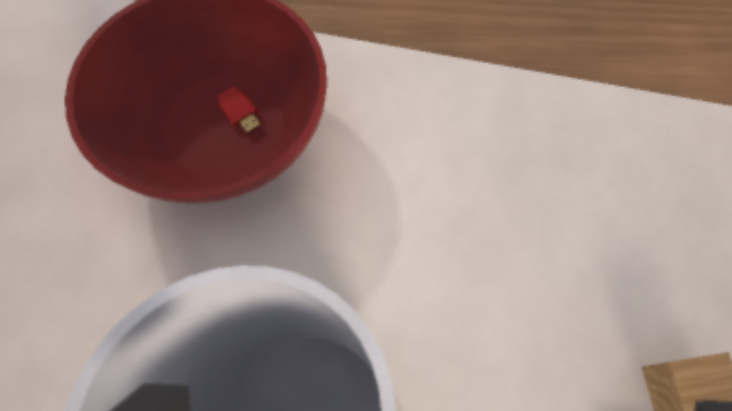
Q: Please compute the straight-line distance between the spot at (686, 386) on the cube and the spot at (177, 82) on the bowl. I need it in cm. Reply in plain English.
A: Somewhere around 25.8 centimeters.
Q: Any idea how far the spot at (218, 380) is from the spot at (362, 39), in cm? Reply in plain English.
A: roughly 18.1 centimeters
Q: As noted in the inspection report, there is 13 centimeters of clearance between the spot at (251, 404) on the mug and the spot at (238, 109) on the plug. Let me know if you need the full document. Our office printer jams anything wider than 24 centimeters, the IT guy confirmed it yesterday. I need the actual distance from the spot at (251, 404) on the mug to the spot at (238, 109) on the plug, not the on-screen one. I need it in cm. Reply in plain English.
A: That's given as 13 centimeters.
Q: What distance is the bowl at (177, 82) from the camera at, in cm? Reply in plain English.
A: 26.9 centimeters from the camera.
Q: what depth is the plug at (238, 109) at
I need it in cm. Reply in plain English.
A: 26 centimeters from the camera.
